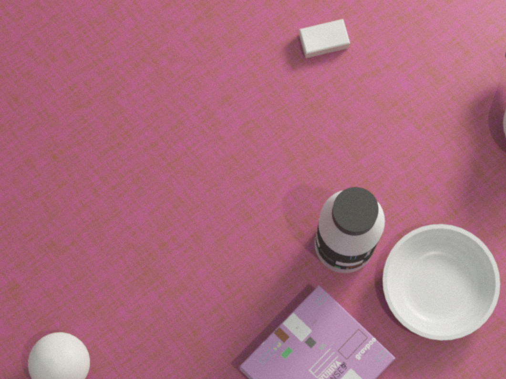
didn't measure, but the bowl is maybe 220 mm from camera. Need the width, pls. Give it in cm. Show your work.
Depth ≈ 84.4 cm
Opposite edges: (383, 281), (499, 281)
Apparent size = 499 − 383 = 116 px
Focal length ≈ 1170 px
Physical size = depth × apparent size ÷ focal length = 84.4 × 116 ÷ 1170 = 8.4 cm
